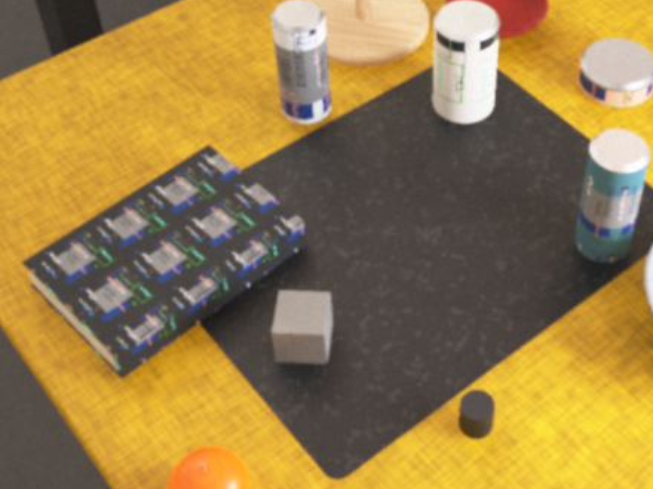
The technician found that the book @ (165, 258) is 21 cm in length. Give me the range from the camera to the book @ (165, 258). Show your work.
Real size ≈ 21.0 cm (your figure)
Edges: (68, 323), (257, 184)
Size in the image = √((257 − 68)² + (323 − 184)²) = 235 px
Focal length ≈ 1090 px
Depth = focal length × real size ÷ size in the image = 1090 × 21.0 ÷ 235 = 97.4 cm
